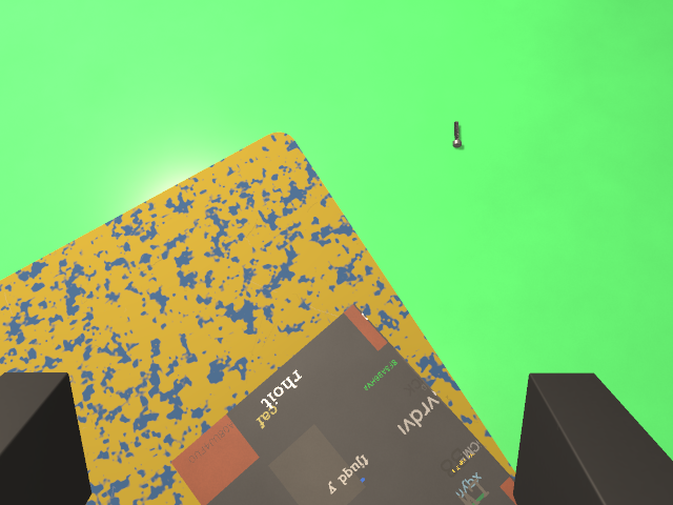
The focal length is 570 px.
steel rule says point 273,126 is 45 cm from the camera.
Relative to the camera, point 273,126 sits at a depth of 45 cm.
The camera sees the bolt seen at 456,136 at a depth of 43.4 cm.
